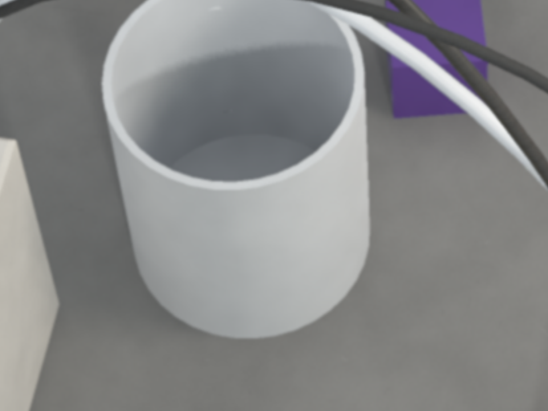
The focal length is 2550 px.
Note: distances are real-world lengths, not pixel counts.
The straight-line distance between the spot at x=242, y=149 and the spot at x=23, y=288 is 13 cm.
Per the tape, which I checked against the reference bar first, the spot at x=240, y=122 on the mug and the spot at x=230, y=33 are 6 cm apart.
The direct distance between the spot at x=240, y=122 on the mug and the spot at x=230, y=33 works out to 6 cm.
